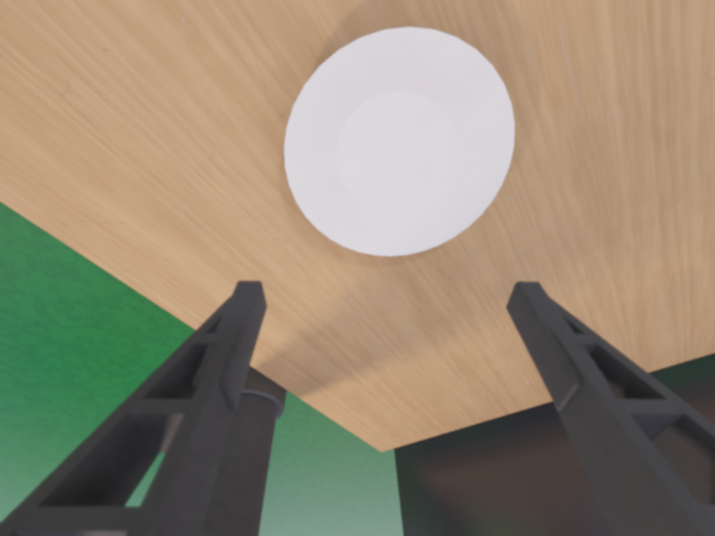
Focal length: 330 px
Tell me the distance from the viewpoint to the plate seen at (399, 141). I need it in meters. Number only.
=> 0.229
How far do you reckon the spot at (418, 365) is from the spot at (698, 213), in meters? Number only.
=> 0.299
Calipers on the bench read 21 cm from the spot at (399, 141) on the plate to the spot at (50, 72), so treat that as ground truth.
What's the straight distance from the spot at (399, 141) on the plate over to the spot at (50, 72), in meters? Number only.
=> 0.21
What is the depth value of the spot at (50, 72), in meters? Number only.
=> 0.191
